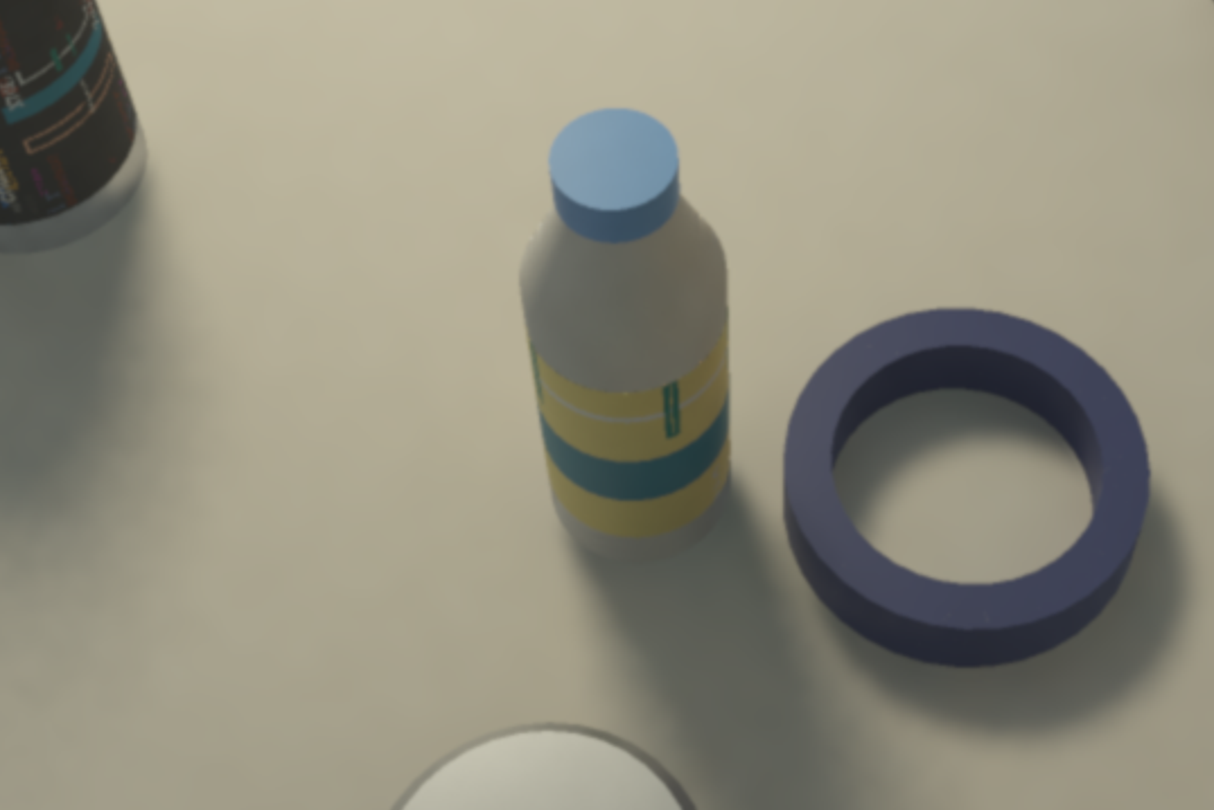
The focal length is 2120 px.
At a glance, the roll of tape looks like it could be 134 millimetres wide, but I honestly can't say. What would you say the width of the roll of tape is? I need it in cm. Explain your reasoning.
Distance from the camera ~ 58.7 cm
Opposite edges: (784, 487), (1147, 487)
Size in the image = 1147 - 784 = 363 px
Real size = distance from the camera * size in the image / focal length = 58.7 * 363 / 2120 = 10.1 cm
